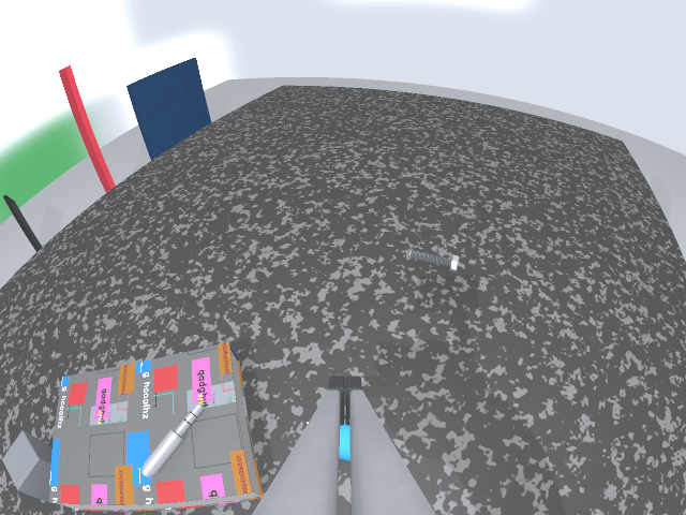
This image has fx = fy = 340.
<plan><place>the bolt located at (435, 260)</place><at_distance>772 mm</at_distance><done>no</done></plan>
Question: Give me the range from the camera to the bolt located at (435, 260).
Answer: 356 mm

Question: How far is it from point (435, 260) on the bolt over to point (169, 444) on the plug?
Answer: 304 mm

